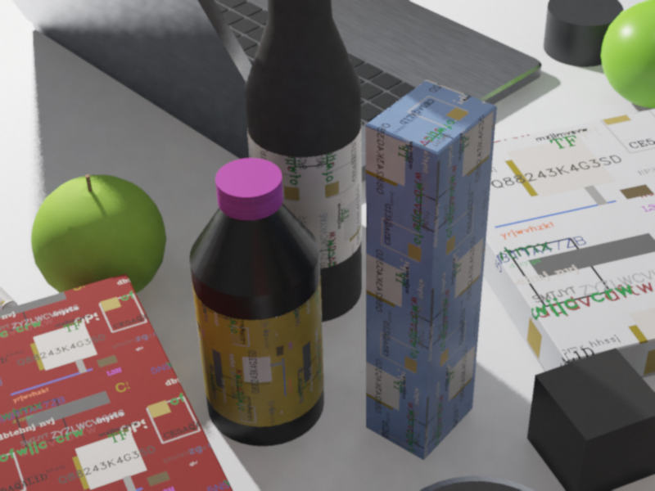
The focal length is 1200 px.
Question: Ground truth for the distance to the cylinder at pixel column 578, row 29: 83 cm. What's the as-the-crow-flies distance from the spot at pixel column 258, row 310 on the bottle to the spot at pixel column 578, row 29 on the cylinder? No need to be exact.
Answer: Approximately 41 cm.

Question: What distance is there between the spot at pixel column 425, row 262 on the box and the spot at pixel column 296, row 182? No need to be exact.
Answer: Approximately 11 cm.

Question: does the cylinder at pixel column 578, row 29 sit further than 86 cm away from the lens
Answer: No.

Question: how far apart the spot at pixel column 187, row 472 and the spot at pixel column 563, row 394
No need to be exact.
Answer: Approximately 17 cm.

